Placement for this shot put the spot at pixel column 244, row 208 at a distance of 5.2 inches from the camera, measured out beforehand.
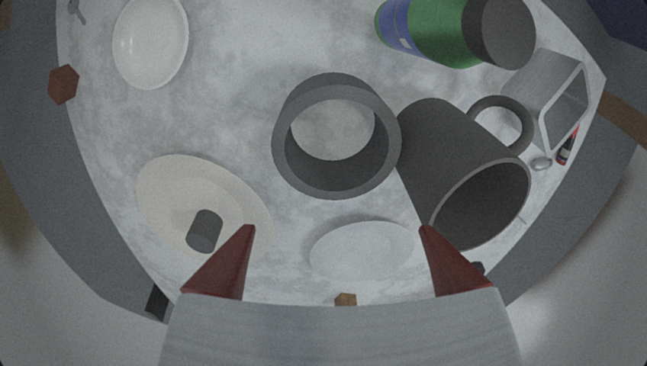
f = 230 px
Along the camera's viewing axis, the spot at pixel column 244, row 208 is 5.2 inches out.
